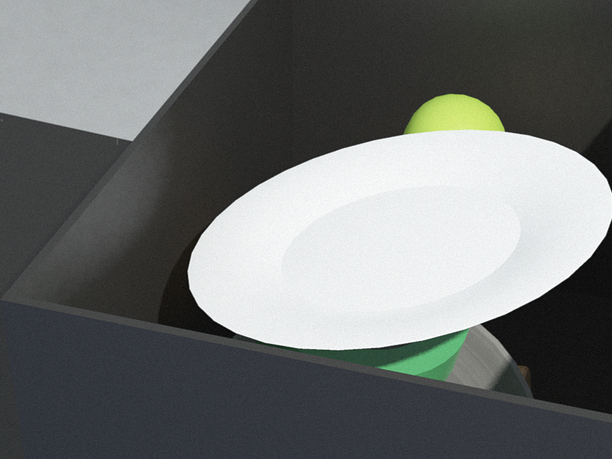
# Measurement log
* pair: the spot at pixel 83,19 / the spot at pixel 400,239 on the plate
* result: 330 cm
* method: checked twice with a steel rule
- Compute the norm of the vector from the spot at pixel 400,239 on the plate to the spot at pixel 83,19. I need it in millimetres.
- 3300 mm
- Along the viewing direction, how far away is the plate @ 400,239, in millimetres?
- Around 783 mm
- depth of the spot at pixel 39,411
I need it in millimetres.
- Around 669 mm
